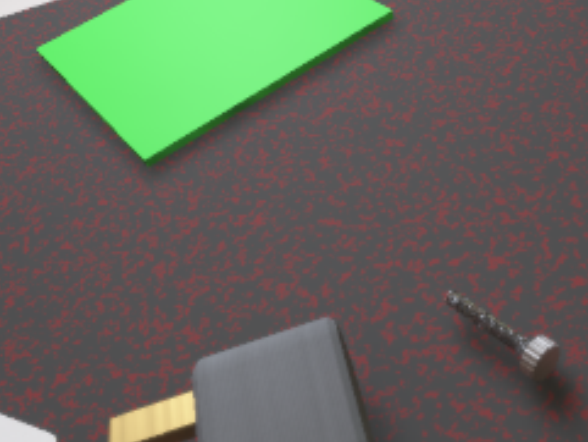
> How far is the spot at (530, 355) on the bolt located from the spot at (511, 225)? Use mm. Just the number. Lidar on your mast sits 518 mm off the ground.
37
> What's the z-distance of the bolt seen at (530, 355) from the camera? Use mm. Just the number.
147
